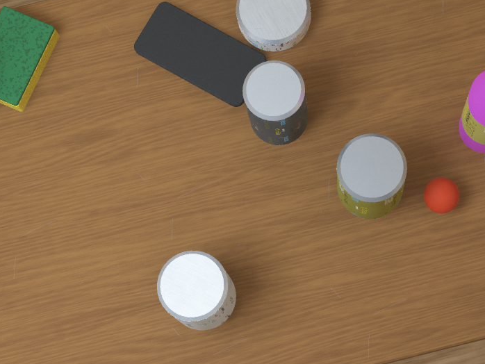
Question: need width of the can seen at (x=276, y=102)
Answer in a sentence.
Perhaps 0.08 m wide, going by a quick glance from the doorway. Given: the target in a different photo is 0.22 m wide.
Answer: The width across the can seen at (x=276, y=102) works out to 0.06 m.

